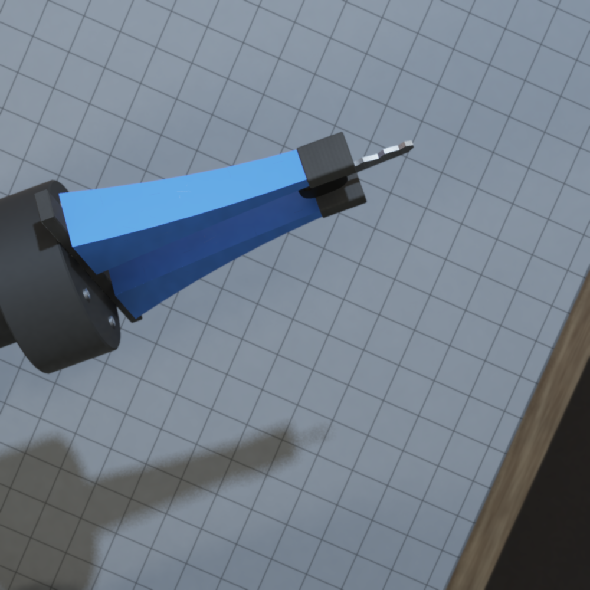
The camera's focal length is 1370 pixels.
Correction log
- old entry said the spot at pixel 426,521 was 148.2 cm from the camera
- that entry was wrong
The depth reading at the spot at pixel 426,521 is 88 cm.
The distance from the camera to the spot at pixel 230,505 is 88 cm.
